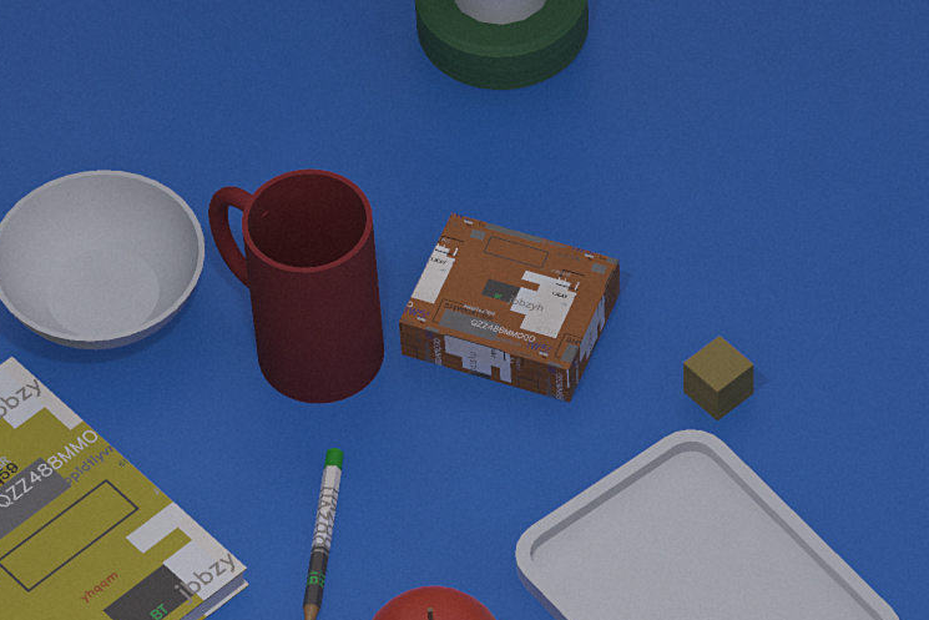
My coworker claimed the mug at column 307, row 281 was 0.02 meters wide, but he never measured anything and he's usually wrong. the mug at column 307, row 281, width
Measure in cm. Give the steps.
Distance from the camera ≈ 257.6 cm
Edges: (250, 301), (377, 271)
Size in pixels = sqrt((377 - 250)^2 + (301 - 271)^2) = 130 px
Focal length ≈ 5150 px
Real size = distance from the camera * size in pixels / focal length = 257.6 * 130 / 5150 = 6.5 cm
